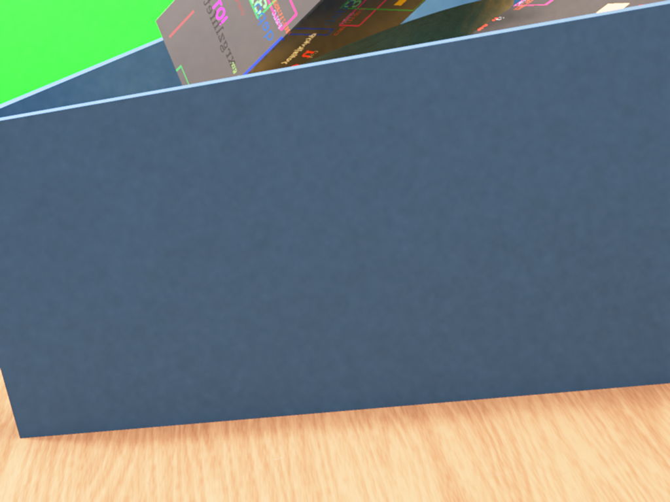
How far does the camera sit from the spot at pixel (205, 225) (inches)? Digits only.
36.8
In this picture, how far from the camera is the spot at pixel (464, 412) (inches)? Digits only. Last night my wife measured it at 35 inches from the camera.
35
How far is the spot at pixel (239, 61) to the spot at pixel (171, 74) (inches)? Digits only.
7.5
